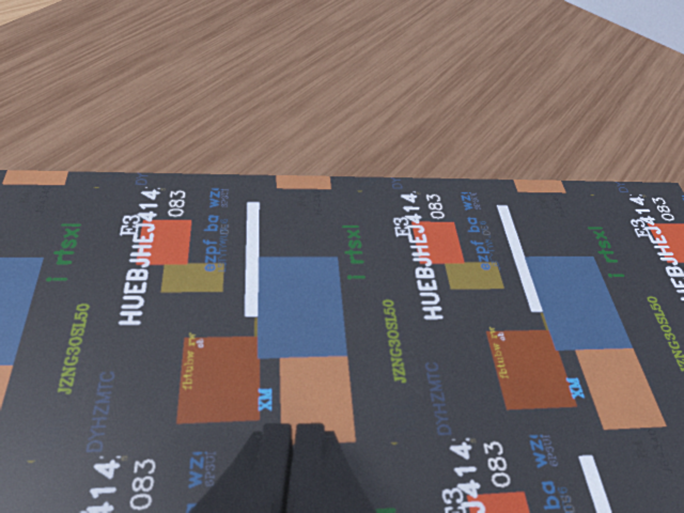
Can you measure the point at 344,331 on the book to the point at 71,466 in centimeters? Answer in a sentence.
Between the point at 344,331 on the book and the point at 71,466, the distance is 6.5 cm.
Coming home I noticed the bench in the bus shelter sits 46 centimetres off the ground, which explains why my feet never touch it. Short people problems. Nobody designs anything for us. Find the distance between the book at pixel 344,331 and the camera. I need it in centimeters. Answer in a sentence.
The camera is separated from the book at pixel 344,331 by 13.5 cm.
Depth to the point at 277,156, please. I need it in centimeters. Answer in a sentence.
The camera depth at the point at 277,156 is 20.2 cm.
